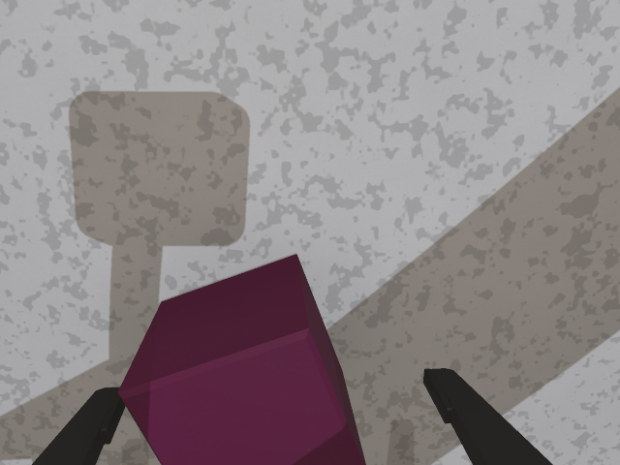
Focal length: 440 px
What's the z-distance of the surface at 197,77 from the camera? 0.124 m
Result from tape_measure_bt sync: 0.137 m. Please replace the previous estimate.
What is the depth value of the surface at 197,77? 0.137 m
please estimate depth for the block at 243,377 0.112 m
